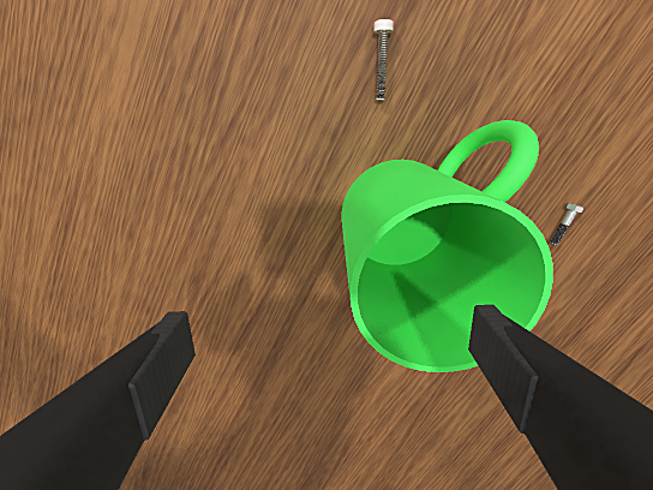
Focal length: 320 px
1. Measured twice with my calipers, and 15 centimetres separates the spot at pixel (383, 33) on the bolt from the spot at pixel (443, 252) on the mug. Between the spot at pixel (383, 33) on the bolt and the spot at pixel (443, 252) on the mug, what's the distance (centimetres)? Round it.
15 centimetres
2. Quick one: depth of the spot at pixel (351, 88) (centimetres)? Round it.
21 centimetres
